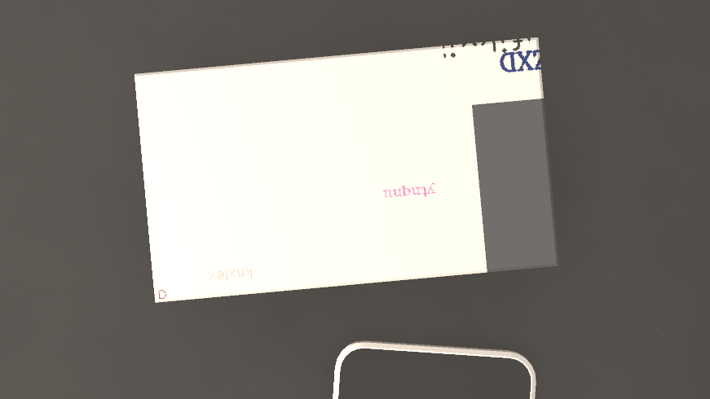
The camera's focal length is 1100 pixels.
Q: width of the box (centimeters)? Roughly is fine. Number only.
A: 7
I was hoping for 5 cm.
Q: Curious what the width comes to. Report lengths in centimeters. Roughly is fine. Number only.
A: 7
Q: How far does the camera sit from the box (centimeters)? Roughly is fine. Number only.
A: 32
